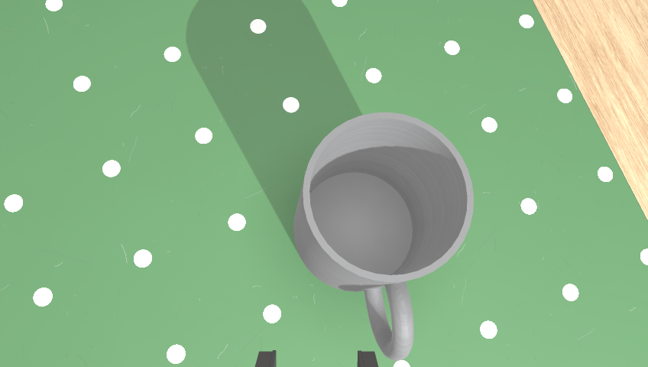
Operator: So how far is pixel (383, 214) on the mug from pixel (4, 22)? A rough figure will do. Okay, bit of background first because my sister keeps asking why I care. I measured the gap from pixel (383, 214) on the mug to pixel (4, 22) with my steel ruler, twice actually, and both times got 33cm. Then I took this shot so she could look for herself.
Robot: 33cm
